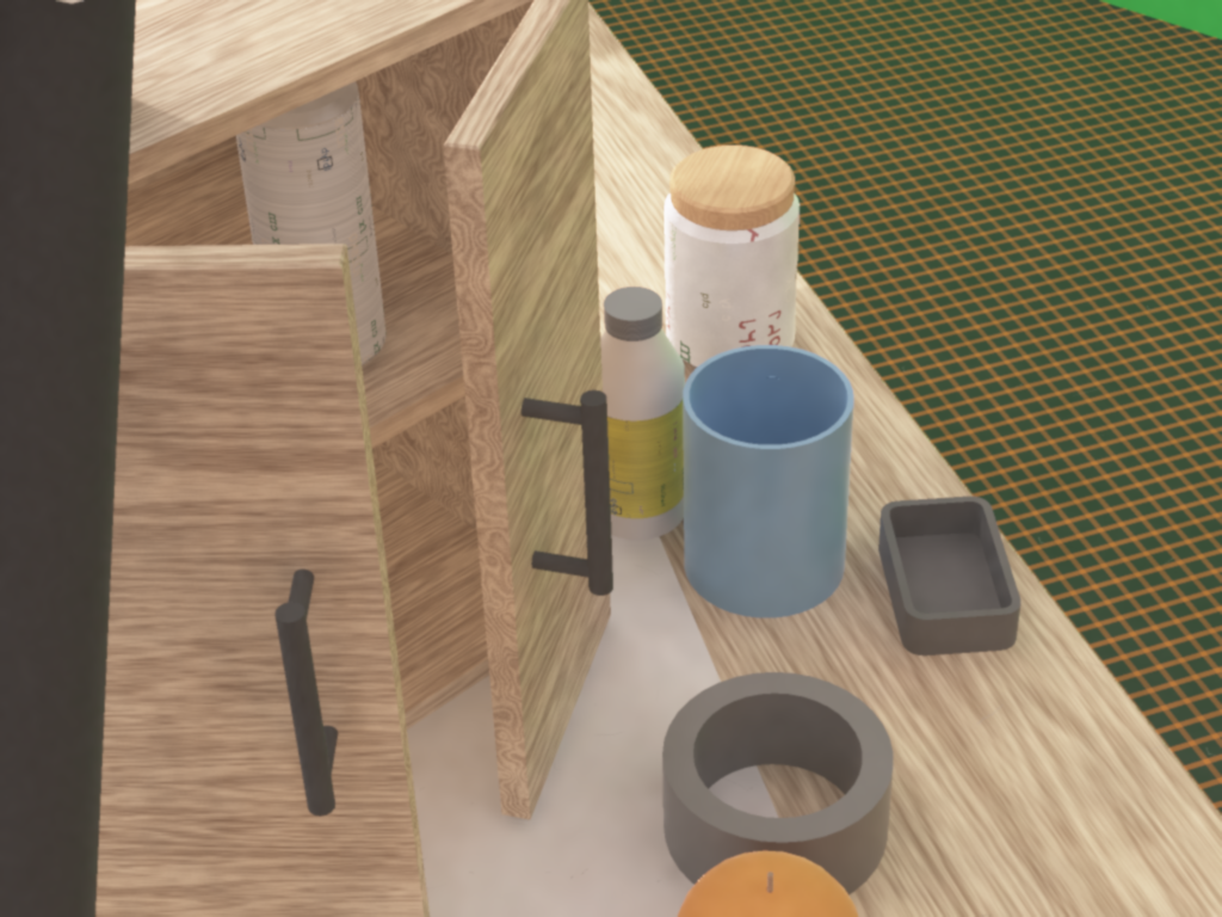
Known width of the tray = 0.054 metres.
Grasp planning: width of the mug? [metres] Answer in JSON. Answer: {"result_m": 0.071}
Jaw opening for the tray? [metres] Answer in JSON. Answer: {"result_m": 0.054}
